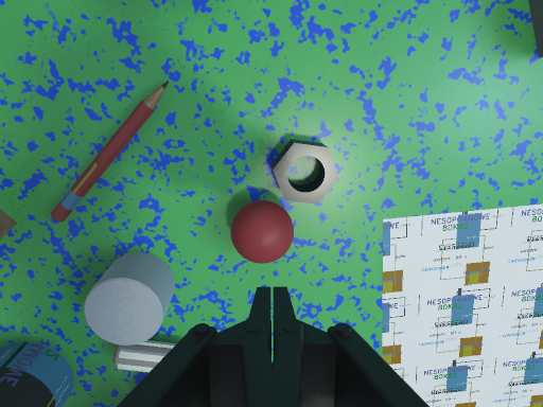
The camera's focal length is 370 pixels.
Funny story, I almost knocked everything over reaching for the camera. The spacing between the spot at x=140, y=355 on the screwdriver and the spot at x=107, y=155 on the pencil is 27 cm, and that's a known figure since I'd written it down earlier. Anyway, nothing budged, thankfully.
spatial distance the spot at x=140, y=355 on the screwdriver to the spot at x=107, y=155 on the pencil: 27 cm.
